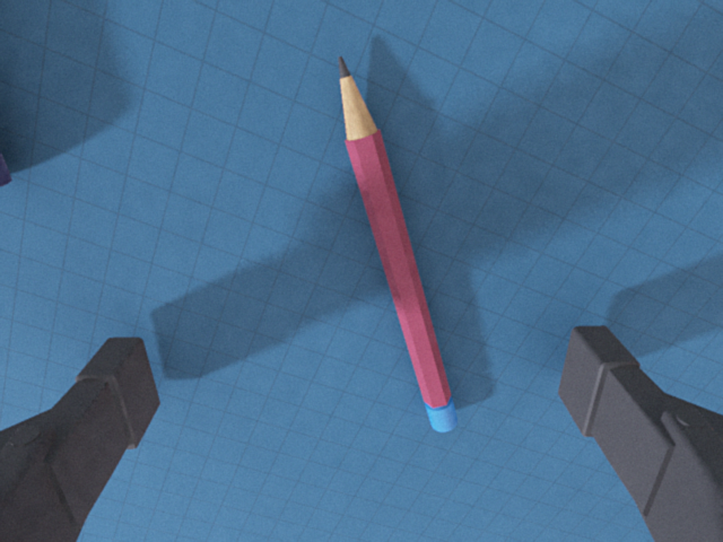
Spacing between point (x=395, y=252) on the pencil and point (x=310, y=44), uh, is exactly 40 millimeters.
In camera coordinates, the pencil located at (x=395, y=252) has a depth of 89 millimeters.
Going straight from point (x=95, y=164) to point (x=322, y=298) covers 51 millimeters.
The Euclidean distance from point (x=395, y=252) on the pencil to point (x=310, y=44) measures 40 millimeters.
